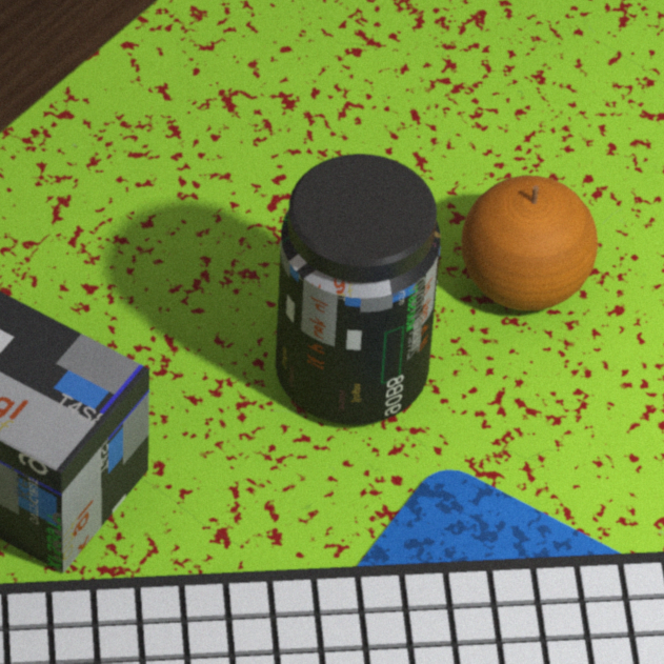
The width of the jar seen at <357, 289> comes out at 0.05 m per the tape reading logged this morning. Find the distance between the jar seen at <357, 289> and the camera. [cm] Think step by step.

Real size = 5.0 cm, as given
Endpoints: (279, 284), (434, 293)
Size in the image = √((434 - 279)² + (293 - 284)²) = 155 px
Focal length ≈ 4240 px
Depth = focal length × real size / size in the image = 4240 × 5.0 / 155 = 136.8 cm
